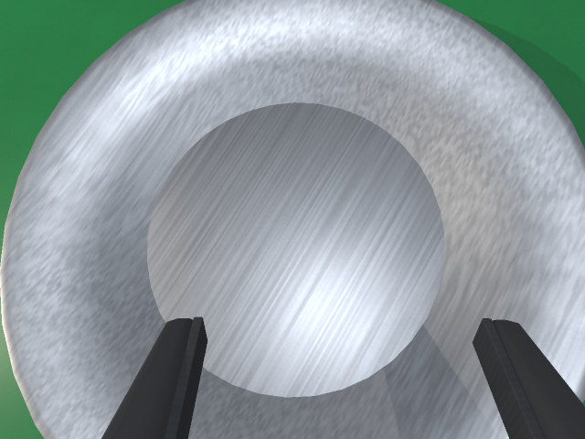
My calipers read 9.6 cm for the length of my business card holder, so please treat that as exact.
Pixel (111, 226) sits 14.4 cm from the camera.
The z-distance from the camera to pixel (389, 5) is 14 cm.
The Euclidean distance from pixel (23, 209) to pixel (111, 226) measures 2.6 cm.
